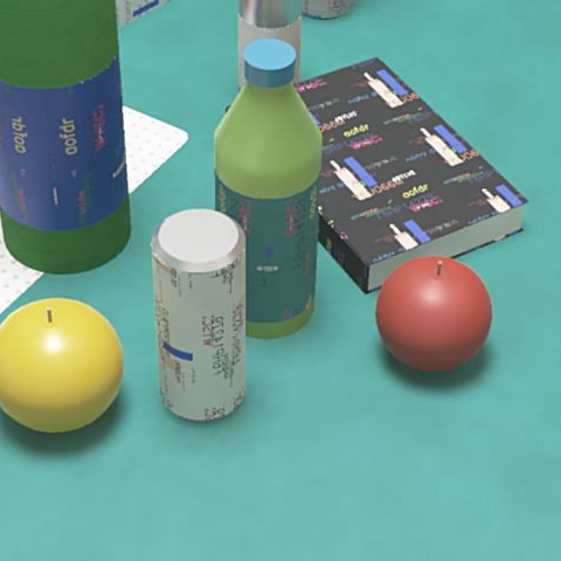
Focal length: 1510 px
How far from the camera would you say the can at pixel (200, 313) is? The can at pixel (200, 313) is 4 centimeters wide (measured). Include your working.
Actual span = 4.0 cm (your figure)
Opposite edges: (156, 315), (244, 315)
Span in pixels = 244 - 156 = 88 px
Depth = focal length * actual span / span in pixels = 1510 * 4.0 / 88 = 68.6 cm
